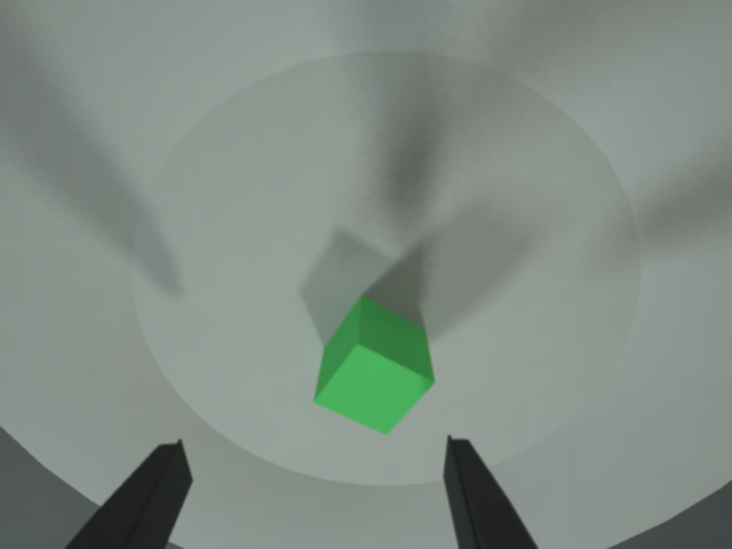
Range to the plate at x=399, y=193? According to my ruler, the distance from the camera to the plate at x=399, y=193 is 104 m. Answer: About 104 mm, going by the photo. Is 104 m a typo?
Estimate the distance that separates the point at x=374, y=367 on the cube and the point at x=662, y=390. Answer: Roughly 97 mm.
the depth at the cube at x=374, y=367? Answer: Roughly 102 mm.
